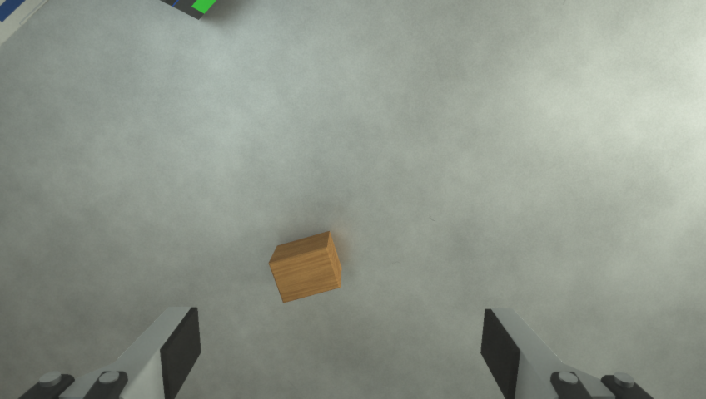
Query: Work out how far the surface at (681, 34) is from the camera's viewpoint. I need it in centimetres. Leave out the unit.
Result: 20.8
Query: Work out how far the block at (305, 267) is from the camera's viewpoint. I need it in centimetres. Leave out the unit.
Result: 20.9
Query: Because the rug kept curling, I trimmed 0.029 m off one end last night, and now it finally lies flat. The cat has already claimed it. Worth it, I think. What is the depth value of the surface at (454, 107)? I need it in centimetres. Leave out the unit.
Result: 21.6
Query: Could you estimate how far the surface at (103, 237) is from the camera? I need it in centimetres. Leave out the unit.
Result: 23.2
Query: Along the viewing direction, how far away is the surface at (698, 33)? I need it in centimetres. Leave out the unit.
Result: 20.8
